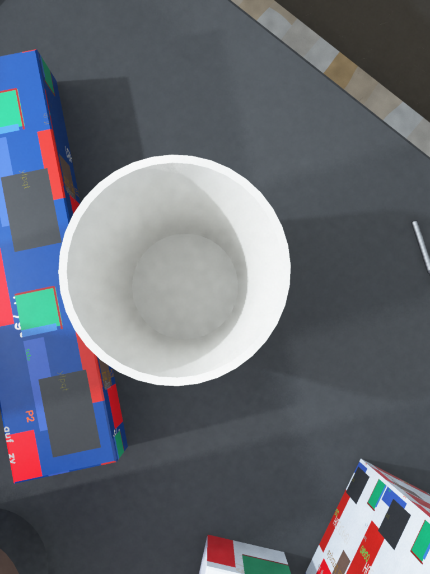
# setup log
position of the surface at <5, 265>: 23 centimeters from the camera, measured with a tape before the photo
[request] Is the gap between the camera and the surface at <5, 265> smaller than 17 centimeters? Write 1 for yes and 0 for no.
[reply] 0
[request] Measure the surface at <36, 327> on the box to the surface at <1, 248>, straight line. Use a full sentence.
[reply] Between the surface at <36, 327> on the box and the surface at <1, 248>, the distance is 3 centimeters.
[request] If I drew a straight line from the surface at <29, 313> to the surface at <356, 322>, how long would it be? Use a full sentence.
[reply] In the real scene, the surface at <29, 313> and the surface at <356, 322> are separated by 13 centimeters, point to point.
